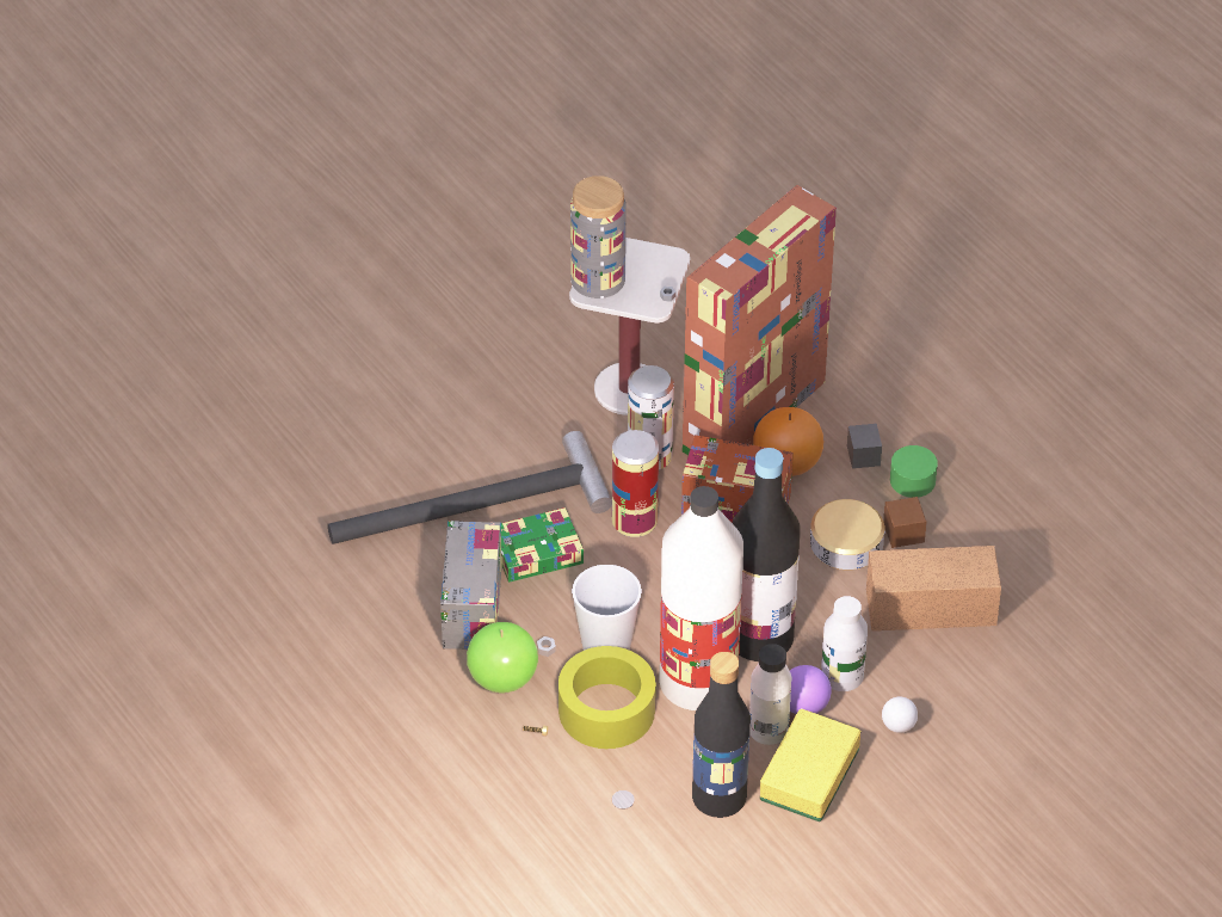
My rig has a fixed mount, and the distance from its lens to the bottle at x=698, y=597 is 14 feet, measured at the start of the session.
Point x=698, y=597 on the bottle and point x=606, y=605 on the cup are 0.7 feet apart.
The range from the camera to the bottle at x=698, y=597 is 14 feet.
